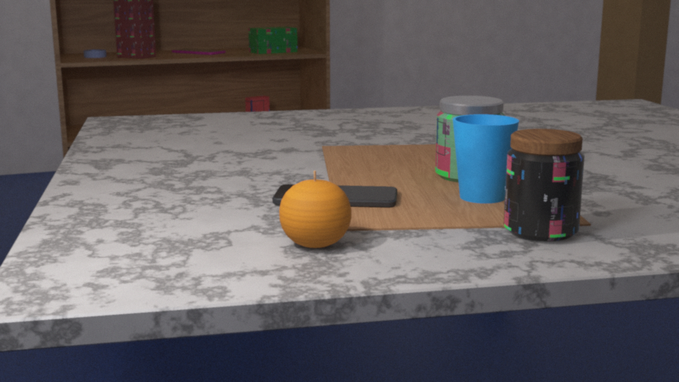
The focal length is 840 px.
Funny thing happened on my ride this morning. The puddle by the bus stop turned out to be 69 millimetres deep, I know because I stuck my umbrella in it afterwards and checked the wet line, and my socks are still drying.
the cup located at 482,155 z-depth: 953 millimetres
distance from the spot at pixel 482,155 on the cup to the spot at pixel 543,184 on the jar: 144 millimetres
